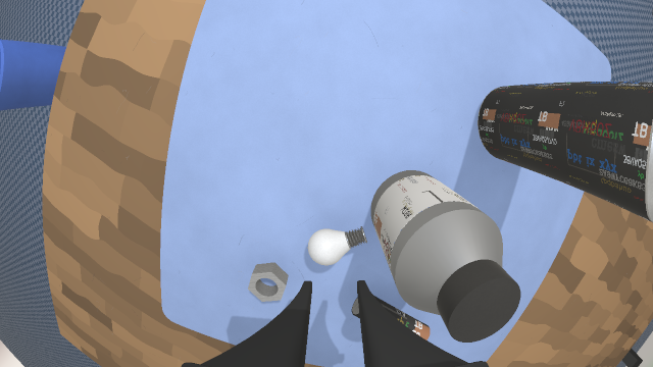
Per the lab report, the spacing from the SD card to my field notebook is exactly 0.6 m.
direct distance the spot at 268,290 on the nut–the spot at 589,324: 0.449 m
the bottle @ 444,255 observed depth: 0.095 m
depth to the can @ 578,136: 0.078 m
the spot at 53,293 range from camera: 0.226 m
